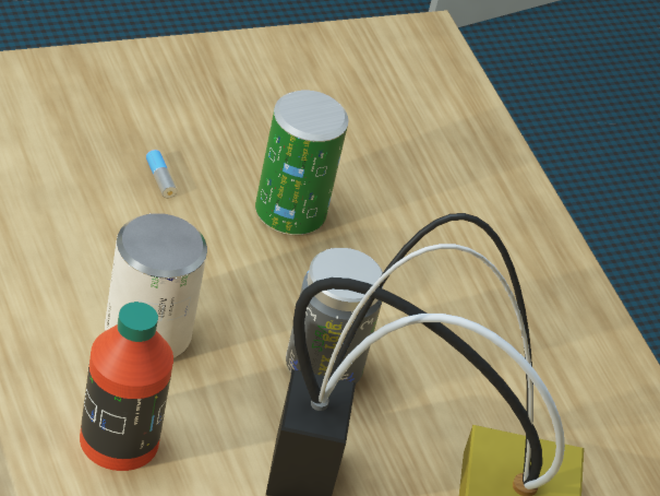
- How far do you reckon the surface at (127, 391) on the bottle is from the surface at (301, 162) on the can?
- About 32 centimeters
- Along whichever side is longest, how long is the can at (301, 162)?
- About 13 centimeters
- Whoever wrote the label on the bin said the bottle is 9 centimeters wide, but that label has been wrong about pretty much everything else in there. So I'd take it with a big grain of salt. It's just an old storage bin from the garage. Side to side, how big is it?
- About 6 centimeters
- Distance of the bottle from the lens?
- About 163 centimeters
